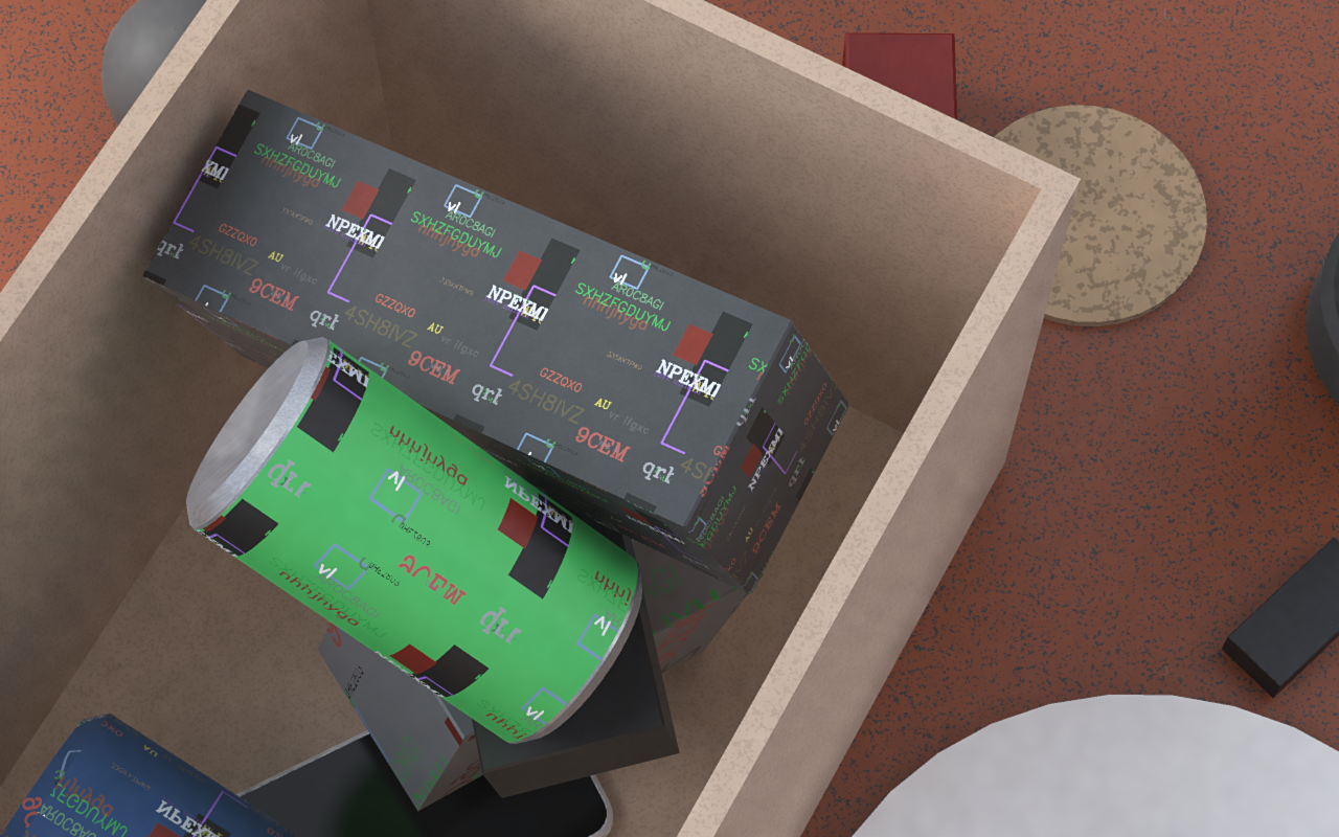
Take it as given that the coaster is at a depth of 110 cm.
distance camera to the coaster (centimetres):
110
